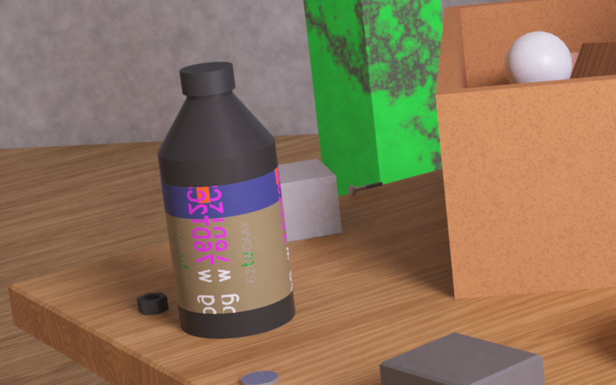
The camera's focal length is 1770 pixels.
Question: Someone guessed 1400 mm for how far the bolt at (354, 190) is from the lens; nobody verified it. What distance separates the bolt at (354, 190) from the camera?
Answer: 1260 mm.

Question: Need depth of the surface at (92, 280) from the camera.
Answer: 1131 mm.

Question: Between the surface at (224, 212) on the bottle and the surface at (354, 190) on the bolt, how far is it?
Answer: 296 mm.

